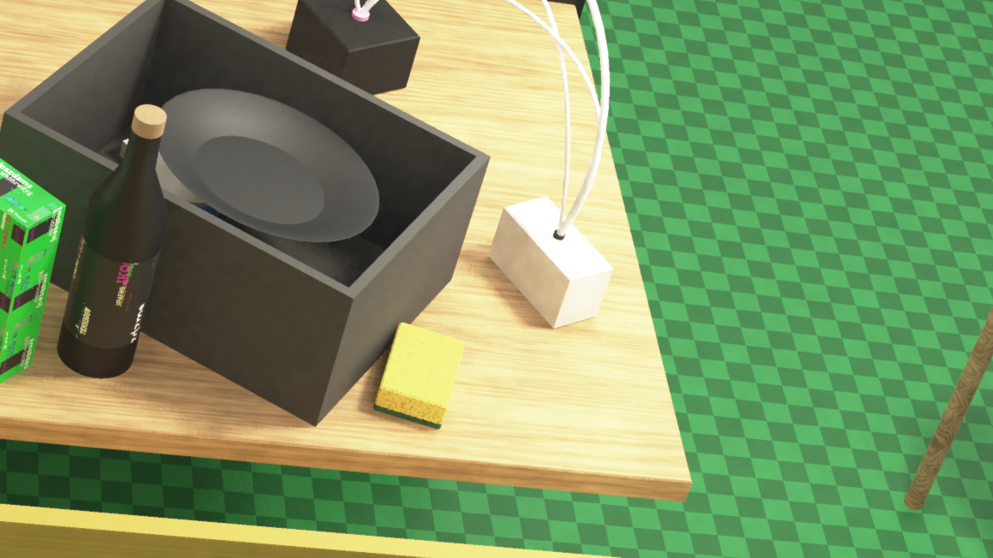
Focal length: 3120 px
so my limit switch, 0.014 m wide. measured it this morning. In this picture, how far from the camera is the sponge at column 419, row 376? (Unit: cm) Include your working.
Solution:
Physical size ≈ 6.9 cm
Edge pixels: (386, 365), (452, 385)
Size in pixels = √((452 - 386)² + (385 - 365)²) = 69 px
Distance from the camera = focal length · physical size / size in pixels = 3120 · 6.9 / 69 = 312.0 cm
